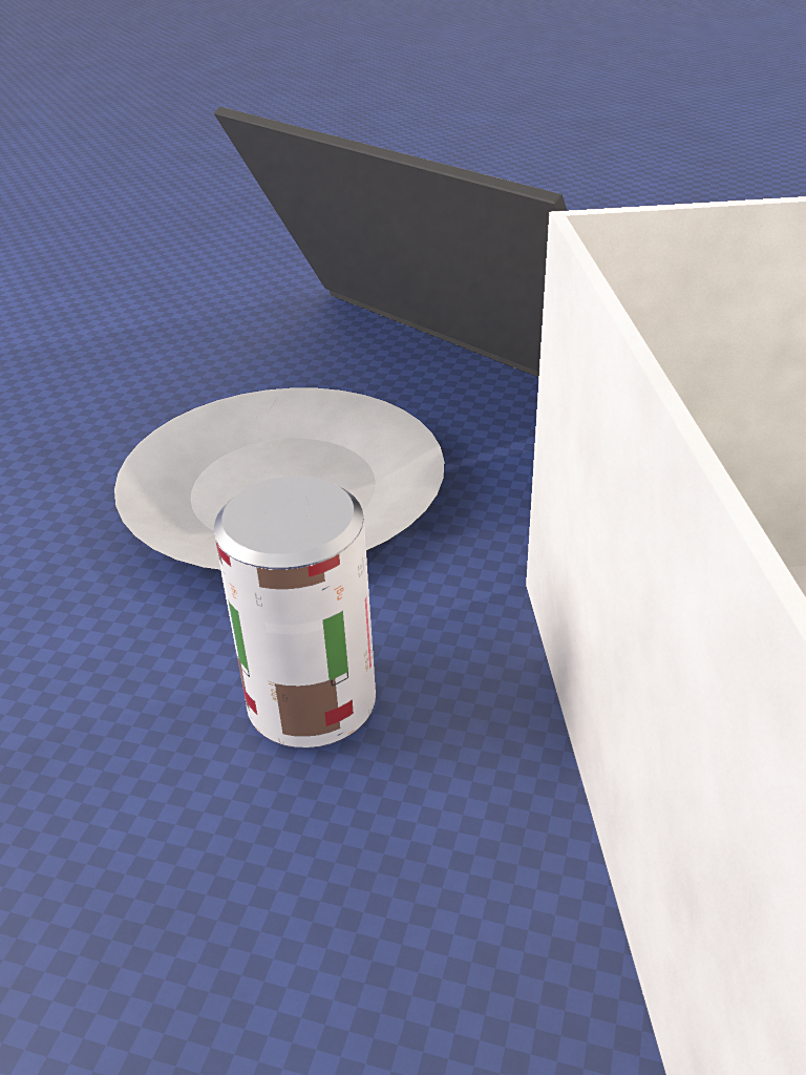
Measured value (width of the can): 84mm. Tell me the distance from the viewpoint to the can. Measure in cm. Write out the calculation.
Actual size ≈ 8.4 cm (your figure)
Endpoints: (230, 617), (368, 606)
Size in the image = sqrt((368 - 230)^2 + (617 - 606)^2) = 138 px
Focal length ≈ 970 px
Distance from the camera = focal length * actual size / size in the image = 970 * 8.4 / 138 = 59.0 cm
